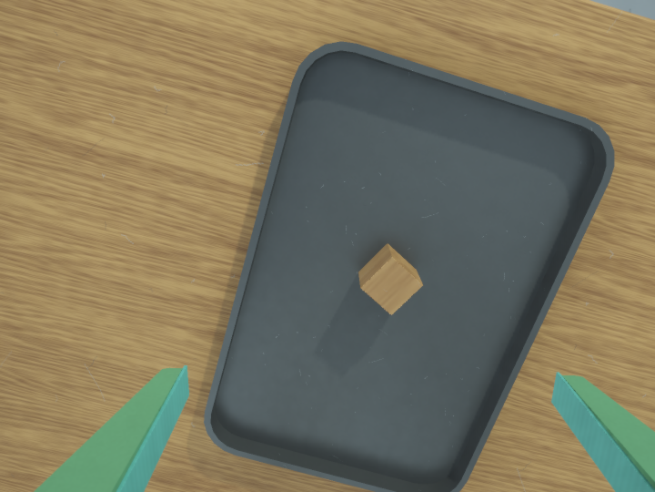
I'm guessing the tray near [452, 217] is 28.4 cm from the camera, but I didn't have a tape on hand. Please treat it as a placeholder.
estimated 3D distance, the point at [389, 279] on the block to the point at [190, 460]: 21.8 cm
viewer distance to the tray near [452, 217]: 31.5 cm
